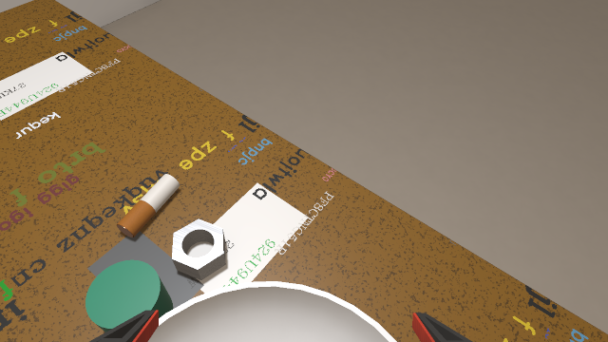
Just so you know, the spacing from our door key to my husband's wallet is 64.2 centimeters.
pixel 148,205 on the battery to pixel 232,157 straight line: 7.9 centimeters.
